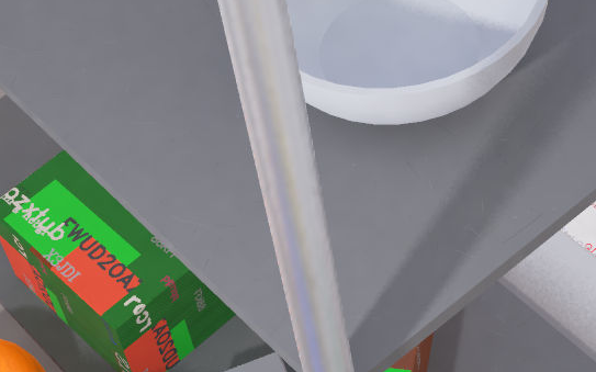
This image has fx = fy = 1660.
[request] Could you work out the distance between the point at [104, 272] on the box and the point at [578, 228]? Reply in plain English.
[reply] A straight line from the point at [104, 272] on the box to the point at [578, 228] would be 1277 mm long.
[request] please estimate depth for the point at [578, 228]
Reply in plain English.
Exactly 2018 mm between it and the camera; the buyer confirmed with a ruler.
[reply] Along the camera's viewing axis, the point at [578, 228] is 2018 mm out.
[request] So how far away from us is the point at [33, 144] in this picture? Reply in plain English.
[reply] Relative to the camera, the point at [33, 144] sits at a depth of 958 mm.
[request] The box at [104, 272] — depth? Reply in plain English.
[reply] The depth of the box at [104, 272] is 817 mm.
